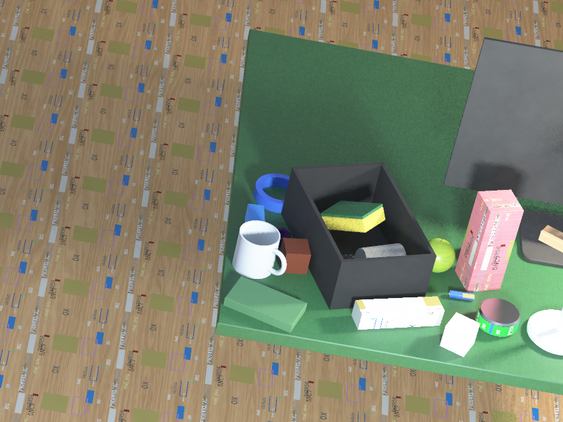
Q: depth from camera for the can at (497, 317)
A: Roughly 5.03 m
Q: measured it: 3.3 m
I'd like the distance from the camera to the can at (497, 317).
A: 3.3 m
